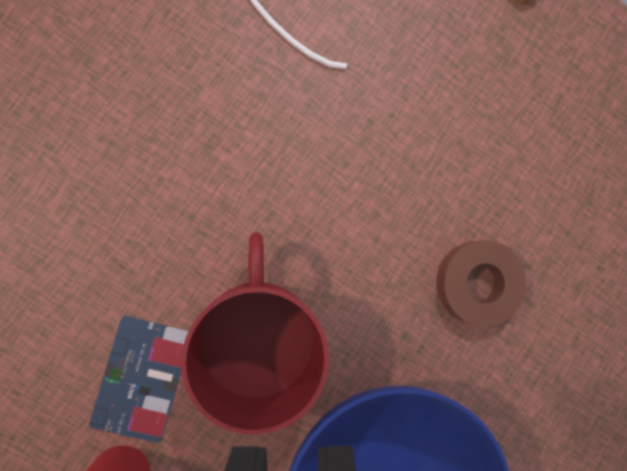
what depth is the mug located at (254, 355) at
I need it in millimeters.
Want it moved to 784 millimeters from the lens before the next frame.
384 mm
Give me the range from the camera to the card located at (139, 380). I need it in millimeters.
378 mm
